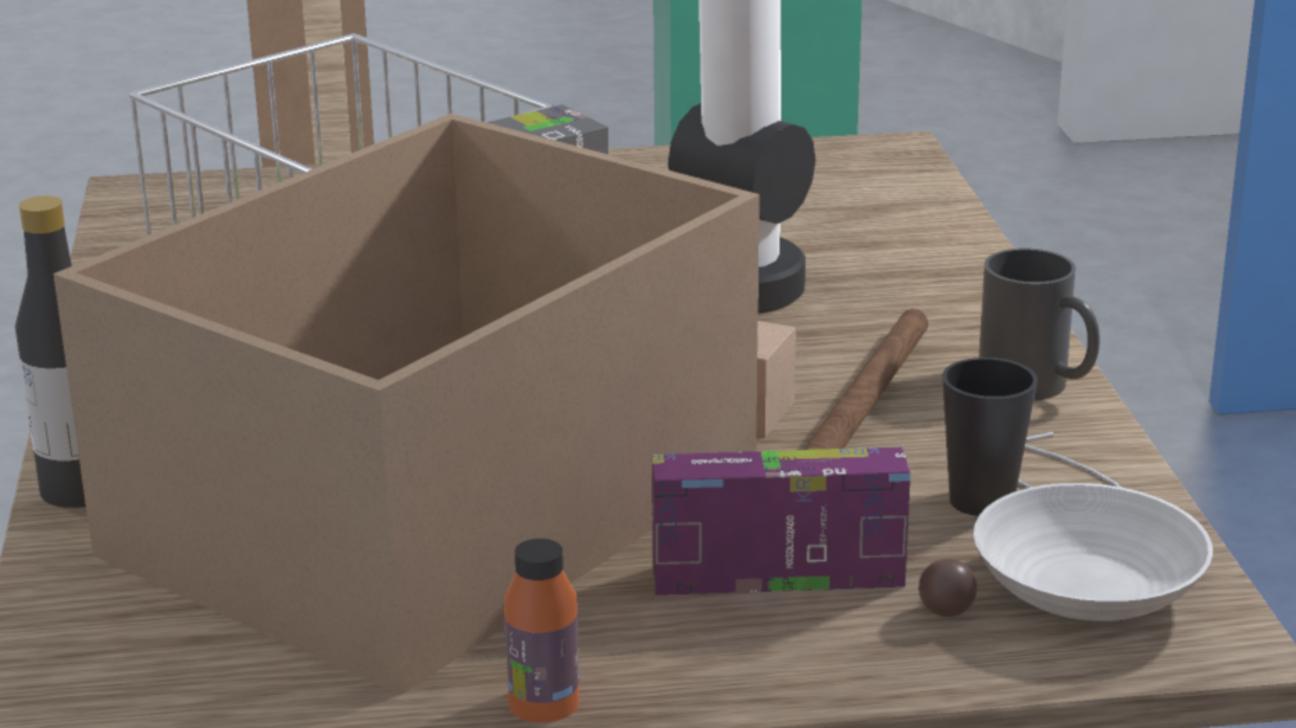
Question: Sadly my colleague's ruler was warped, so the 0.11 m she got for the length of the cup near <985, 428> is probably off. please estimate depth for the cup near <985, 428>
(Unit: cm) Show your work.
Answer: Actual size: about 10.6 cm
Opposite edges: (988, 358), (996, 499)
Size in the image = sqrt((996 - 988)^2 + (499 - 358)^2) = 141 px
Focal length: about 2290 px
Depth = focal length * actual size / size in the image = 2290 * 10.6 / 141 = 172.2 cm
